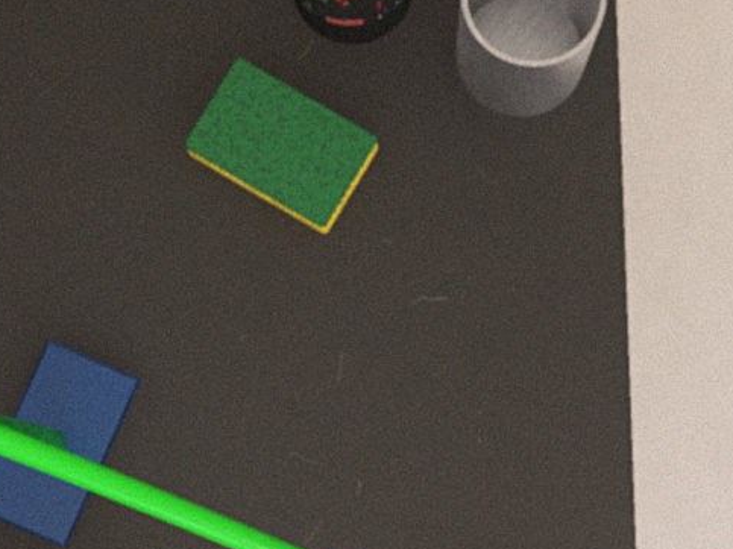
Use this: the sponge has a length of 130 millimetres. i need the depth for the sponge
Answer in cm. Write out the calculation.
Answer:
Real size = 13.0 cm, as given
Edge pixels: (209, 102), (353, 187)
Apparent size = √((353 − 209)² + (187 − 102)²) = 167 px
Focal length ≈ 1680 px
Depth = focal length × real size / apparent size = 1680 × 13.0 / 167 = 130.8 cm
